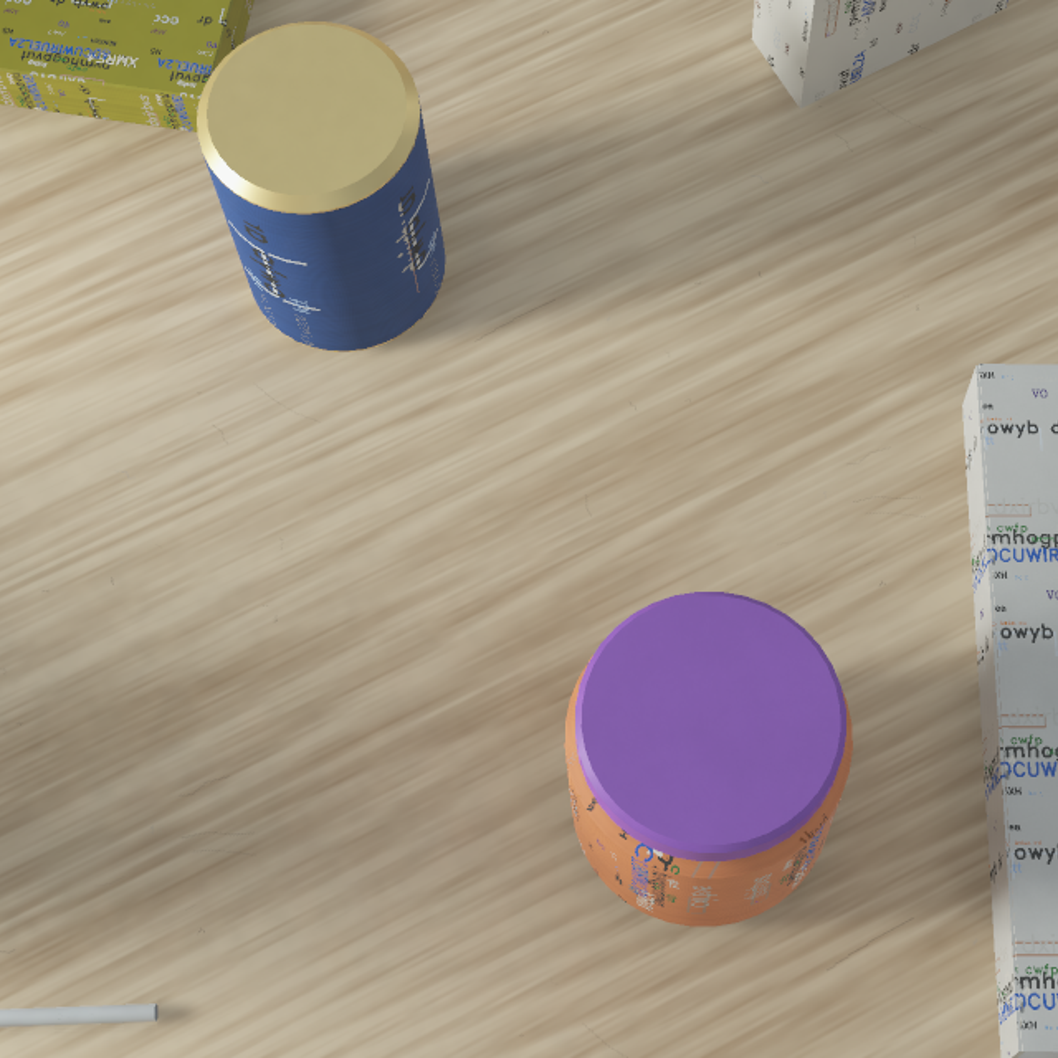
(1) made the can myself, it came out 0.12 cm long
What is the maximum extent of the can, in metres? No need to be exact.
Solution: Roughly 0.12 m. The 0.12 cm figure must have the wrong number or unit.
